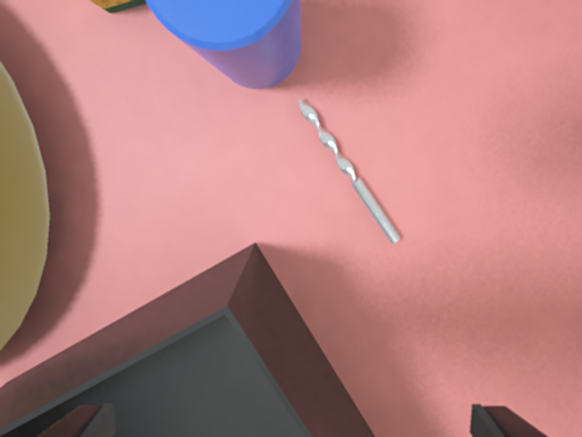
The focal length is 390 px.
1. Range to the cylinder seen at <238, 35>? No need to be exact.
10 cm
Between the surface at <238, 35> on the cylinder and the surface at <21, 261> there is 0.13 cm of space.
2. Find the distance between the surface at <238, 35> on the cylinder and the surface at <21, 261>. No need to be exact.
That 0.13 cm doesn't fit this picture. I'd estimate 15 cm.
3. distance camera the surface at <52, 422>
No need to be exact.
22 cm
